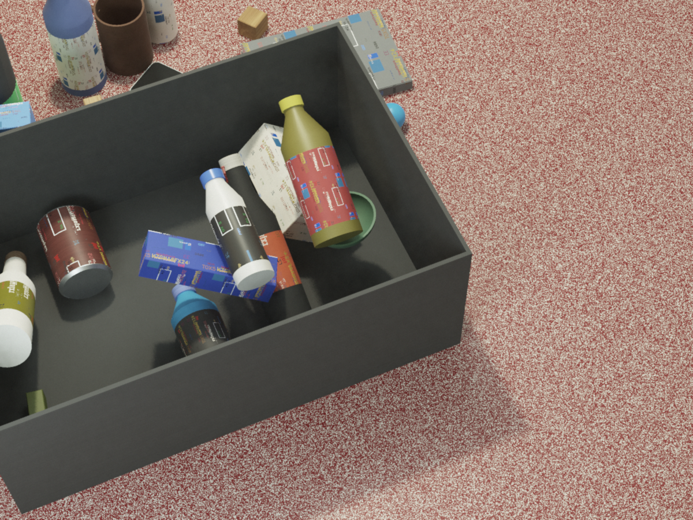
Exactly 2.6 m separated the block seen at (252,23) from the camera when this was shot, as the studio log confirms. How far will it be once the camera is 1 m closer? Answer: That would be 1.6 m.
